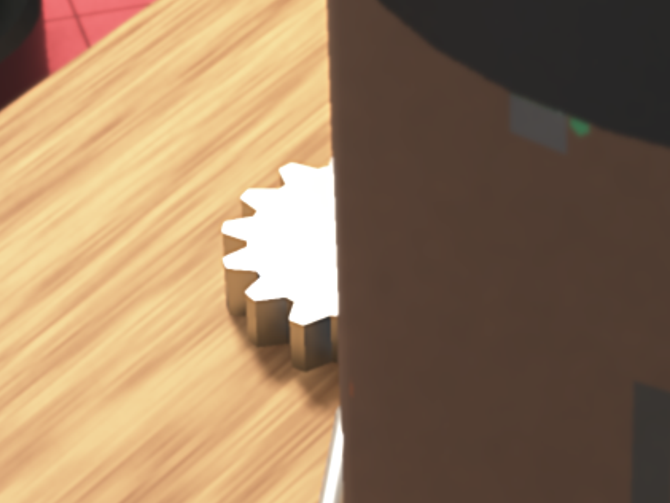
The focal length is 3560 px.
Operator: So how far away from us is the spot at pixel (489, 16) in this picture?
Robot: Roughly 236 mm
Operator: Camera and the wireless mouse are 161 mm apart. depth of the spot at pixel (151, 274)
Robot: Roughly 497 mm
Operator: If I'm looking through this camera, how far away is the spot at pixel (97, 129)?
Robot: Roughly 529 mm
